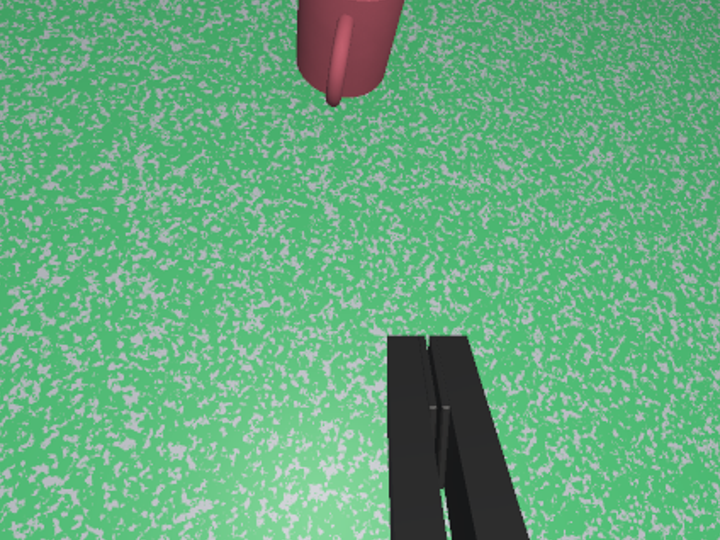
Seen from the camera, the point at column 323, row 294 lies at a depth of 0.298 m.
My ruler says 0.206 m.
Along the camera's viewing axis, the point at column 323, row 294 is 0.206 m out.
